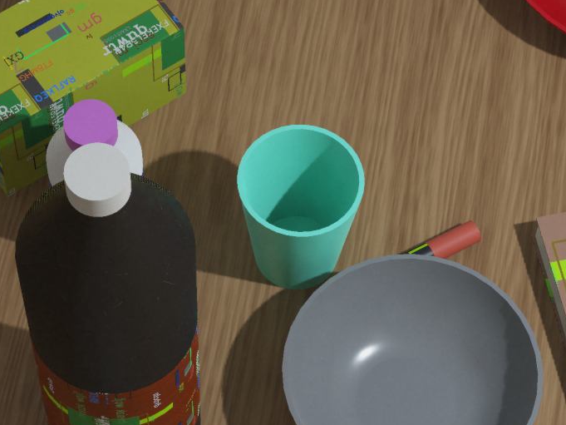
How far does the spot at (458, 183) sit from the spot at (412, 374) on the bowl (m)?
0.135 meters
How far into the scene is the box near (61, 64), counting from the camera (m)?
1.269 meters
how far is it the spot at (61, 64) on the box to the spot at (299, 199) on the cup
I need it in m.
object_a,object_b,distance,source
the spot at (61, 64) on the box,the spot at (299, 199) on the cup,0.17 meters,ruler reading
0.17 meters
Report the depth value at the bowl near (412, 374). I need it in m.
1.303 meters
